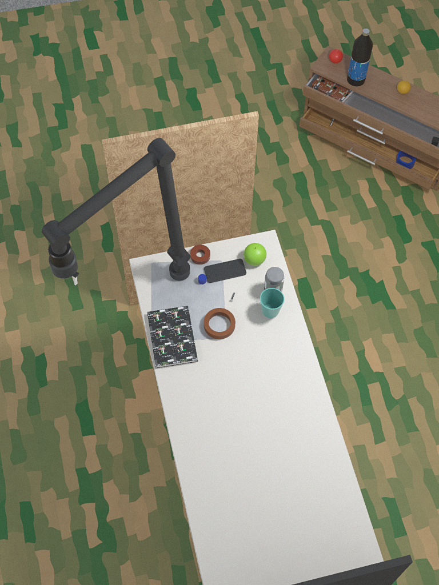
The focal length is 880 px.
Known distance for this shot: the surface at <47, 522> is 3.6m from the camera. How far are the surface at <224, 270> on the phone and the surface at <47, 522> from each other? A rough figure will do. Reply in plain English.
1.3m
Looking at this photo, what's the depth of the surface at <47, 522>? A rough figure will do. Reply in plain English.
The depth is 3.6m.
